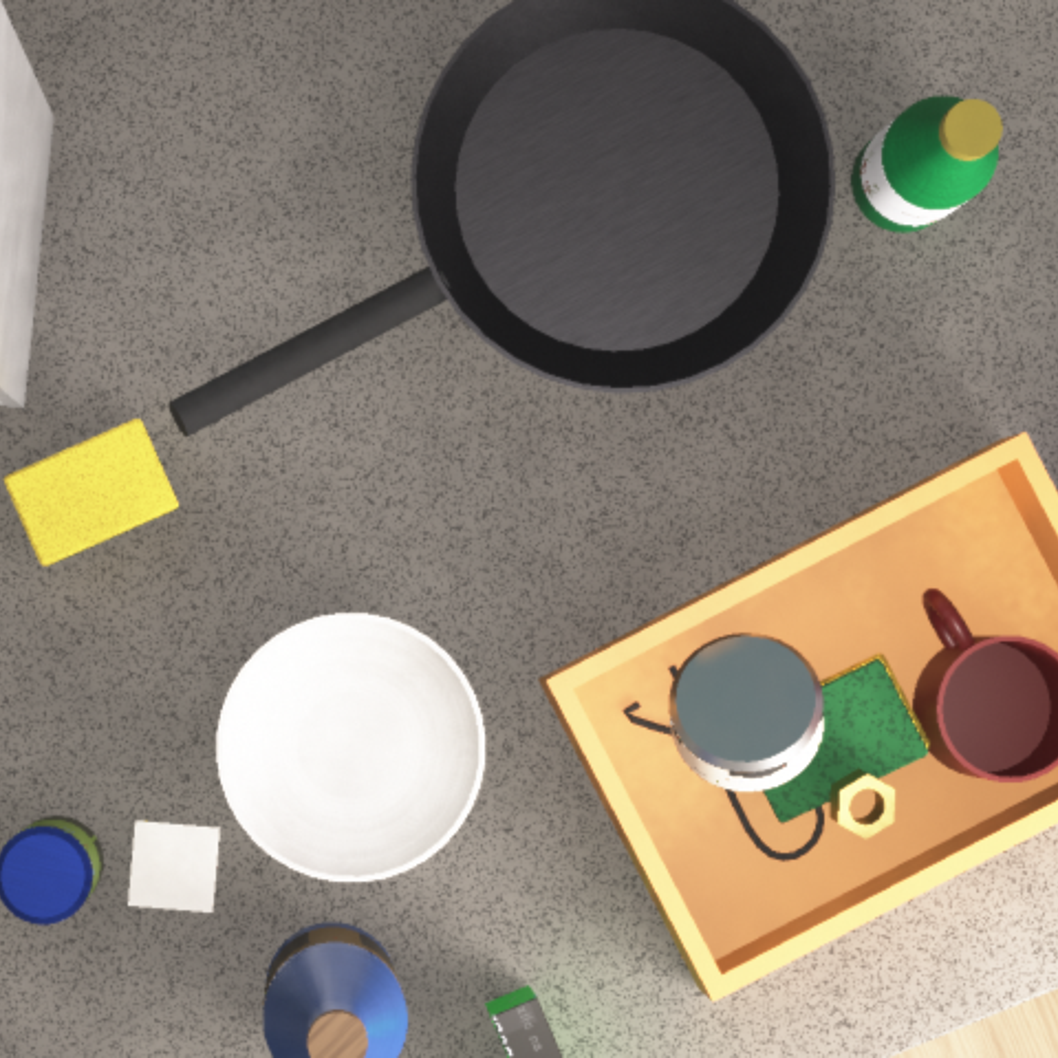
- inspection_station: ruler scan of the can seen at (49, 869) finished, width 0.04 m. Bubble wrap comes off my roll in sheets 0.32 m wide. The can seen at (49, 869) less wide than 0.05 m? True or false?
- True.
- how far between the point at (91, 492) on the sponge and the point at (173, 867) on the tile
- 0.17 m
